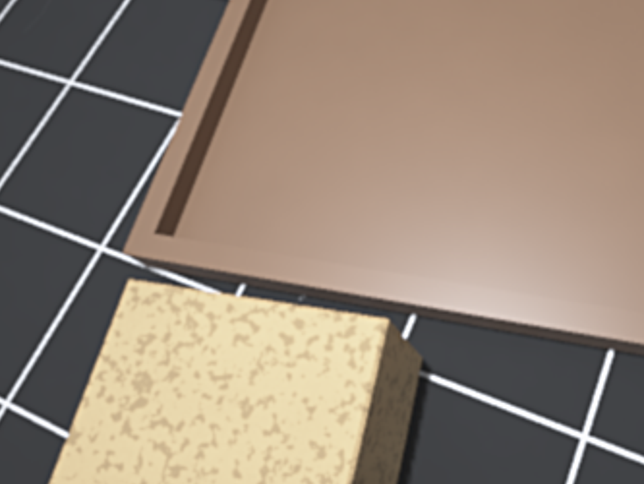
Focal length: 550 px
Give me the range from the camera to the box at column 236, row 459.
0.115 m
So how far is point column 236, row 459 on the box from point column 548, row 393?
0.078 m
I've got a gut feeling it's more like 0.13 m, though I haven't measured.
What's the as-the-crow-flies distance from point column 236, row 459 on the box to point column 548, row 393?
0.078 m
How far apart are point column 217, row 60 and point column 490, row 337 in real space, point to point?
0.132 m
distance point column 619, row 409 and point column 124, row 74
0.21 m
